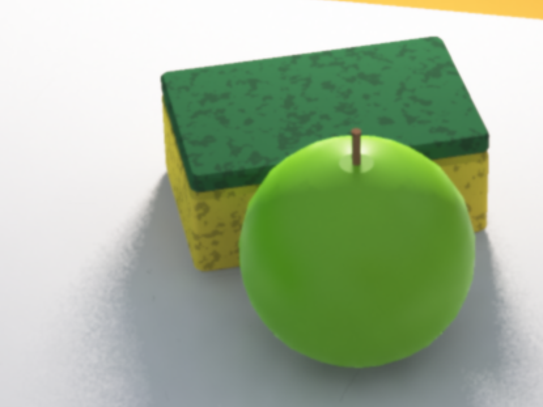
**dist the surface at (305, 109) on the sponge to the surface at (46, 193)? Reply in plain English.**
approx 86mm

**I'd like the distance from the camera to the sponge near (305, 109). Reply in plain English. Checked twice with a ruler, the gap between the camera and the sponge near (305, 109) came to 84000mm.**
It looks closer to 679mm, so I'd double-check that 84000mm.

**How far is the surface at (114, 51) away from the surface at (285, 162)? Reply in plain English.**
It's about 158mm.

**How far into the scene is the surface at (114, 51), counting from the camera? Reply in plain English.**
It's roughly 770mm from the lens.

